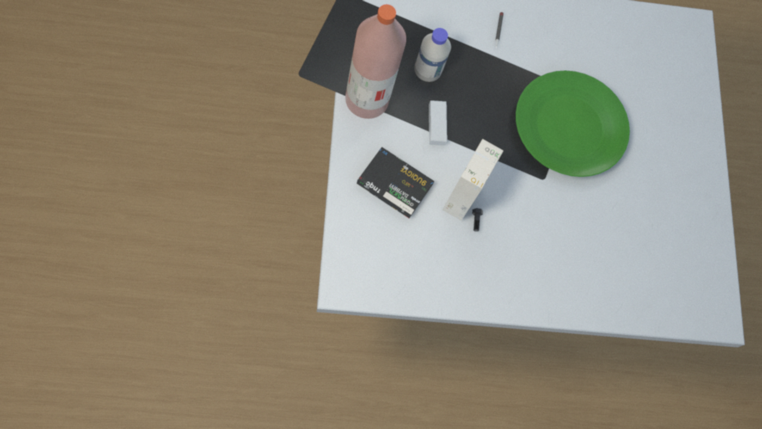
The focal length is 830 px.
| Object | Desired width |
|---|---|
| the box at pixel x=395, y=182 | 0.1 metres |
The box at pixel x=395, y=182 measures 0.12 metres across.
